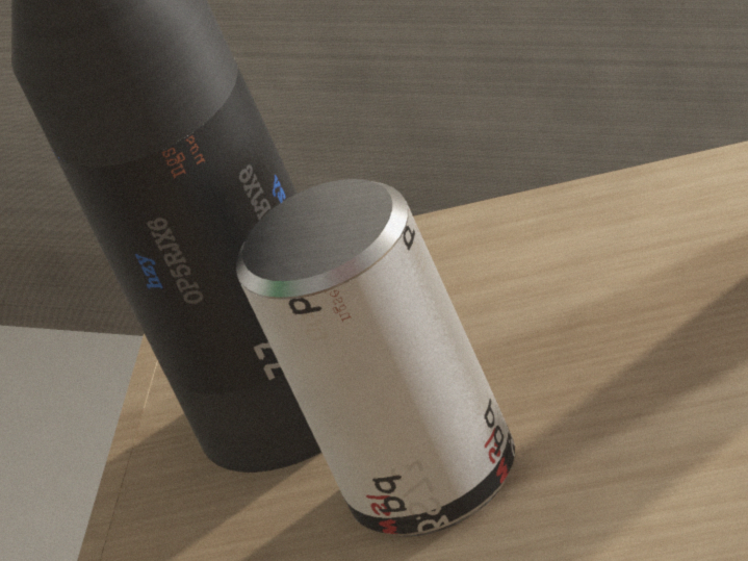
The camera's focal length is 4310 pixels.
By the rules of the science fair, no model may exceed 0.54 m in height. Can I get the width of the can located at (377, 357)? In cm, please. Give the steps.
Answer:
Distance from the camera ~ 155.6 cm
Edges: (295, 397), (457, 319)
Size in pixels = sqrt((457 - 295)**2 + (397 - 319)**2) = 180 px
True size = distance from the camera * size in pixels / focal length = 155.6 * 180 / 4310 = 6.5 cm
